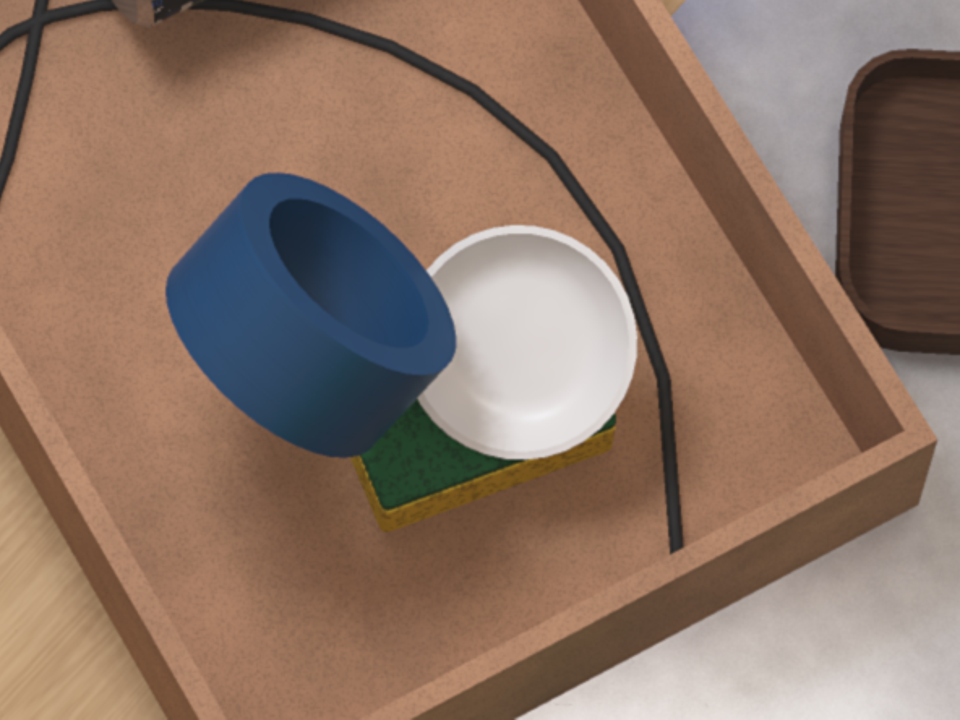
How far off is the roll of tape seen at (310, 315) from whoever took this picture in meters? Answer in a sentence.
The distance from the camera to the roll of tape seen at (310, 315) is 2.33 m.
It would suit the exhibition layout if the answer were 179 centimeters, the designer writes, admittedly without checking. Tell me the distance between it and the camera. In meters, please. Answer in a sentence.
The scene depth at the roll of tape seen at (310, 315) is 2.33 m.
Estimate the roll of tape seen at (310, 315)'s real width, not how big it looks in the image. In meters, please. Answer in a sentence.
In reality, the roll of tape seen at (310, 315) is 0.1 m wide.
